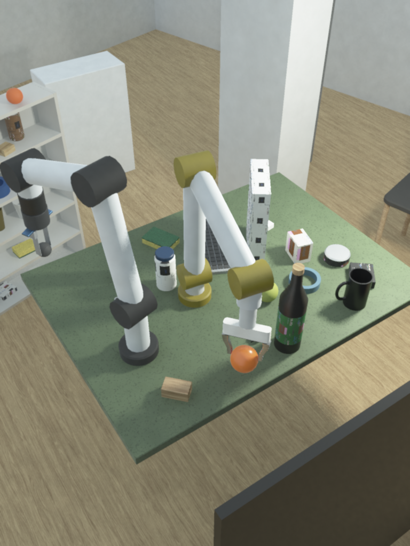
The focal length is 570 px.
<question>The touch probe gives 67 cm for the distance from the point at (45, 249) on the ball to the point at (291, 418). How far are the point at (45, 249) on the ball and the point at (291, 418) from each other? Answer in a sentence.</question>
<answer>In the real scene, the point at (45, 249) on the ball and the point at (291, 418) are separated by 67 cm, point to point.</answer>
